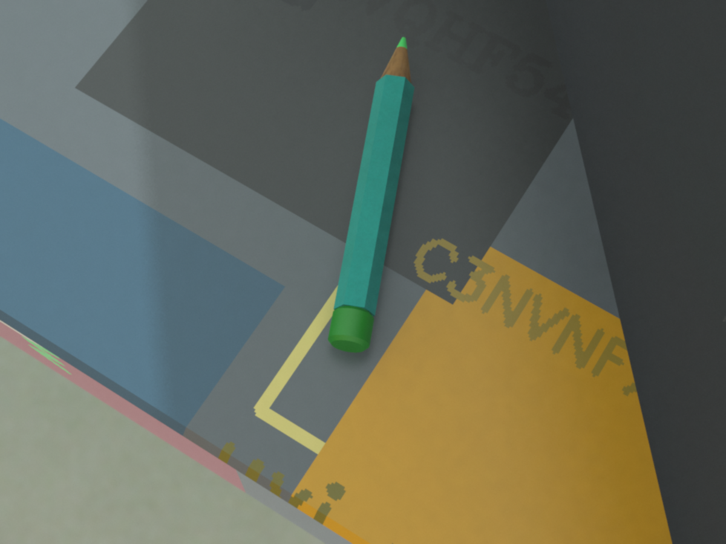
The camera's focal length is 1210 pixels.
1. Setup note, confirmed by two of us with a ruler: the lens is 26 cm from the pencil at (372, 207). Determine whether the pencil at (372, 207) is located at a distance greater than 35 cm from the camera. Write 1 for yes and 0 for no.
0
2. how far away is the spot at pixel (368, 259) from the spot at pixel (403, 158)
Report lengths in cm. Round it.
3
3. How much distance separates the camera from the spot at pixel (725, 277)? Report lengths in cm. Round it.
19
